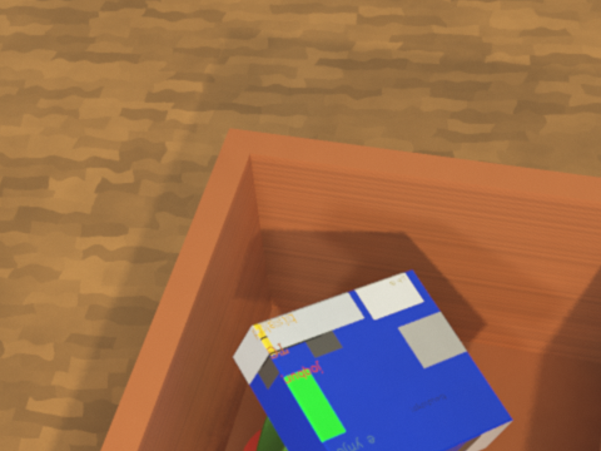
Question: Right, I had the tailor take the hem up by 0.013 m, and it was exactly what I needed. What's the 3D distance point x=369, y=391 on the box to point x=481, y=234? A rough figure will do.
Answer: That's roughly 0.12 m.

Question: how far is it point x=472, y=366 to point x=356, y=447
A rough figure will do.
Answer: Roughly 0.07 m in a straight line.

